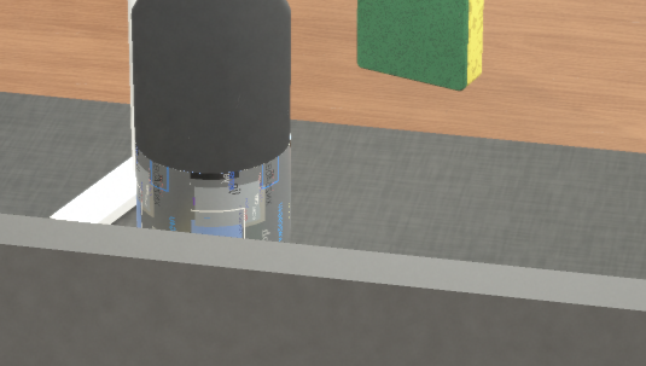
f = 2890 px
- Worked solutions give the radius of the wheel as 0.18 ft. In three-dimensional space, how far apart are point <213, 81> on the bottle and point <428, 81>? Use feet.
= 0.7
